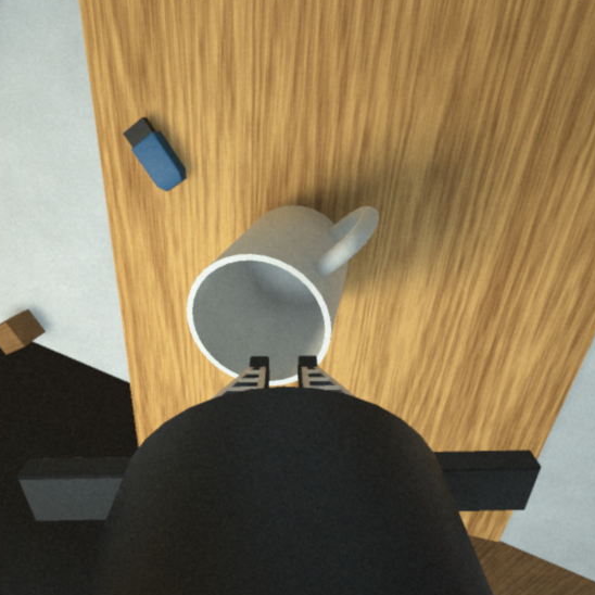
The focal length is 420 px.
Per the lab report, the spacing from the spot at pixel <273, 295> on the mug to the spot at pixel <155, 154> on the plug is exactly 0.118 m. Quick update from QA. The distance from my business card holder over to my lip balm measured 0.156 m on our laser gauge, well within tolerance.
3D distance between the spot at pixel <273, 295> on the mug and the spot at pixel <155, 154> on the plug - 0.118 m
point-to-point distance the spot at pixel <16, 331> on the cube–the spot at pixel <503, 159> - 0.373 m
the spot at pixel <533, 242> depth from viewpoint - 0.248 m
